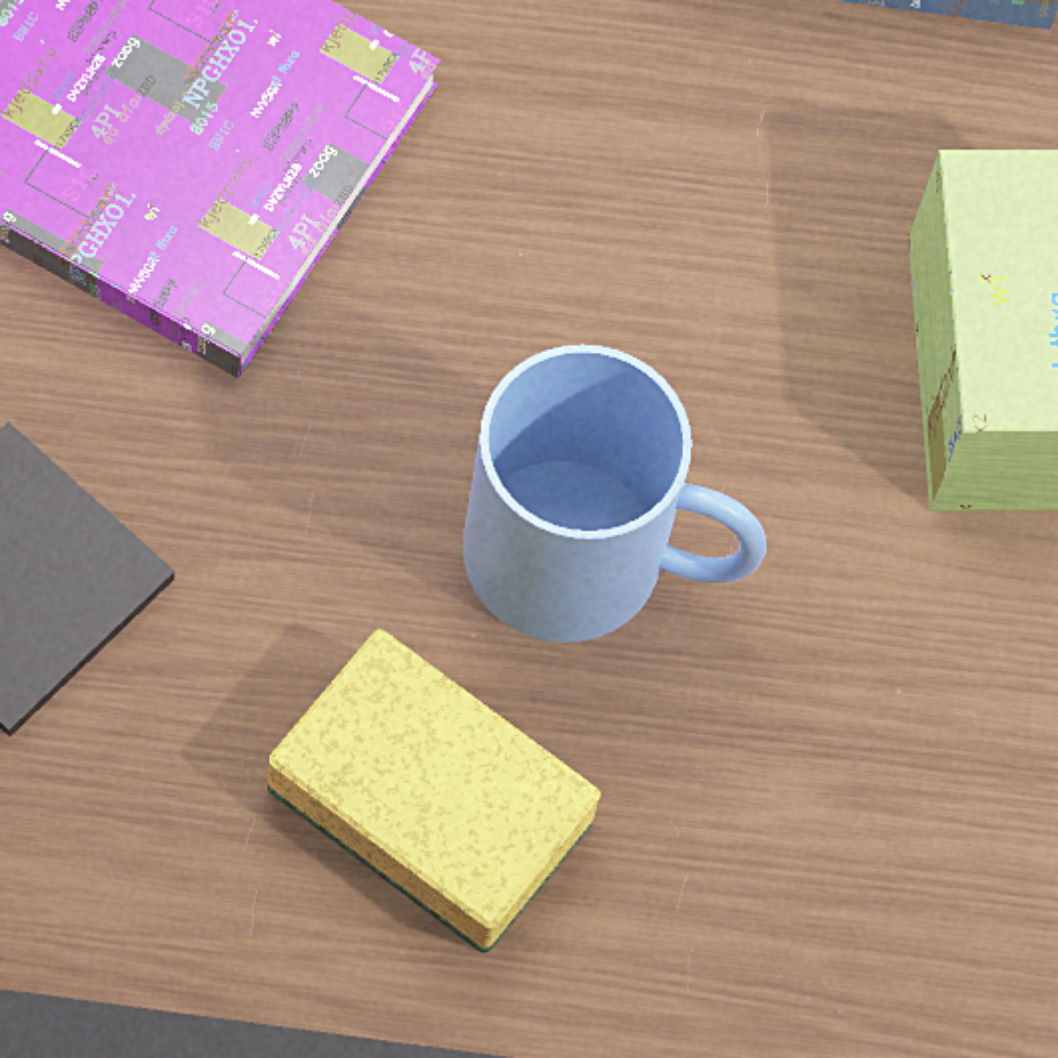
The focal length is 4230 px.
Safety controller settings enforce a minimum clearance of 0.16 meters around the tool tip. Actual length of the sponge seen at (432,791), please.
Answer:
0.11 meters
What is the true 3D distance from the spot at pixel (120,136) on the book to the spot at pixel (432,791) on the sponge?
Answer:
0.31 meters
